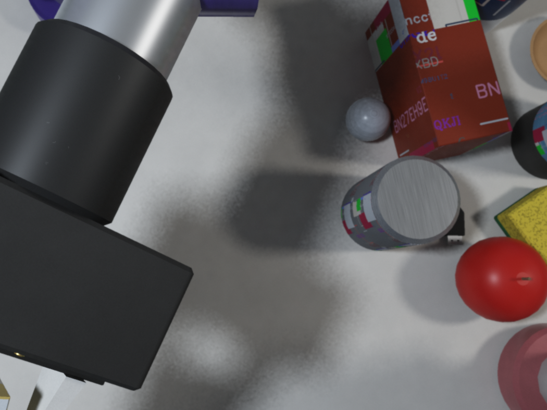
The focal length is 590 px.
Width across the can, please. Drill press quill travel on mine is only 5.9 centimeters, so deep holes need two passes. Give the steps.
Distance from the camera: about 48.8 cm
Edge pixels: (392, 160), (407, 246)
Size in the image = sqrt((407 - 392)^2 + (246 - 160)^2) = 87 px
Actual size = distance from the camera * size in the image / focal length = 48.8 * 87 / 590 = 7.2 cm
